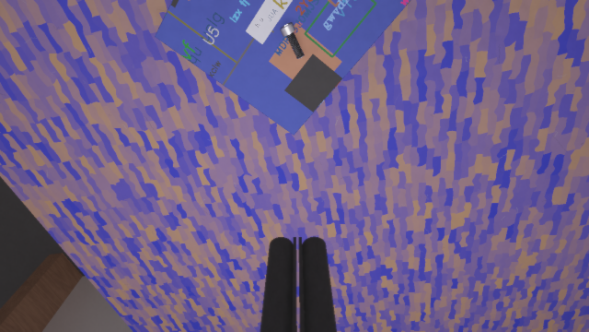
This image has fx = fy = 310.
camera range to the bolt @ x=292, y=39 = 27.5cm
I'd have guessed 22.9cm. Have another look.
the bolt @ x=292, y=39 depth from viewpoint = 27.5cm
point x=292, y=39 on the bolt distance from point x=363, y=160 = 18.5cm
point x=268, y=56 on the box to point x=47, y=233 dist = 172.9cm
